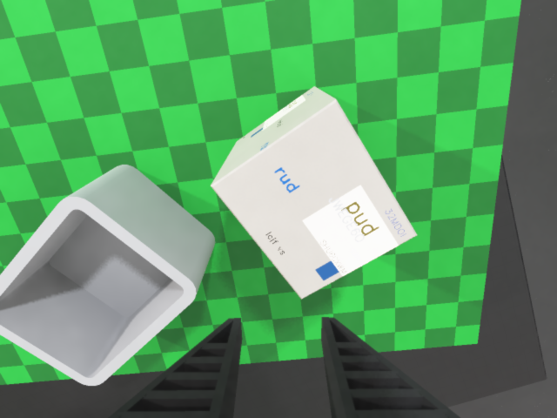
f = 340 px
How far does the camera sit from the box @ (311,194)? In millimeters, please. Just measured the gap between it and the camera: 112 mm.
112 mm
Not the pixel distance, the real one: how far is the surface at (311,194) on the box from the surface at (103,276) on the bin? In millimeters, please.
Approx. 158 mm
